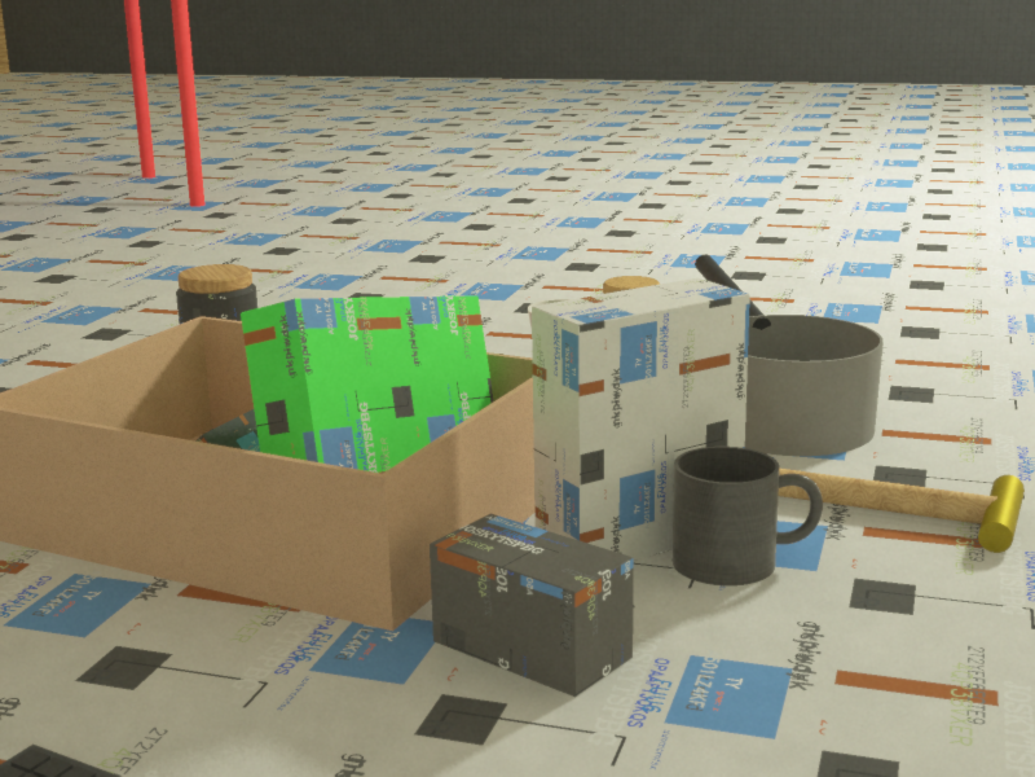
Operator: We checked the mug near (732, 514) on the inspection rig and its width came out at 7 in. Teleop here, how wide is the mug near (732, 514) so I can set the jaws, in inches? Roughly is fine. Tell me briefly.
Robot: In reality, the mug near (732, 514) is 7 in wide.
